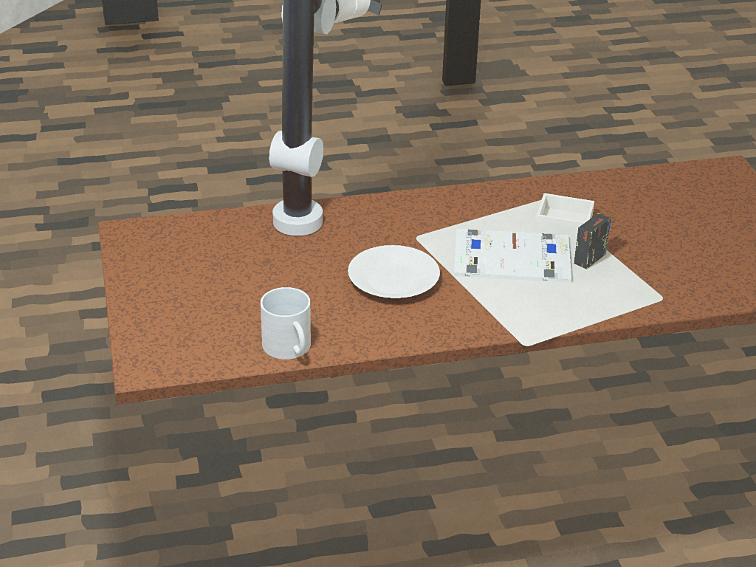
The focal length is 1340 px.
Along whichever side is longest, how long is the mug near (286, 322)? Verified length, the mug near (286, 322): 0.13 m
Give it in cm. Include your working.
Real span = 13.0 cm (as stated)
No estimate is needed, so the answer is 13.0 cm.
